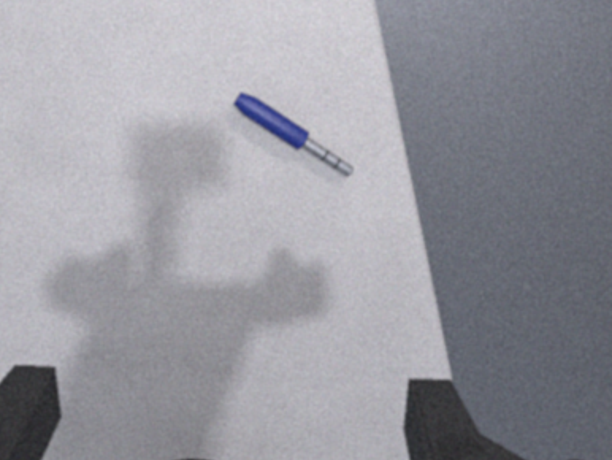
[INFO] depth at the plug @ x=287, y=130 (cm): 33.3
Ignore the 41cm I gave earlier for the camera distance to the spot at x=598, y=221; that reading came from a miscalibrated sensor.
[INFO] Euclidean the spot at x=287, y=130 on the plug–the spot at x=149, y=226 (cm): 9.3
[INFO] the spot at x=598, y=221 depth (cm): 125.9
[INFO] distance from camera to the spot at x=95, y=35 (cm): 32
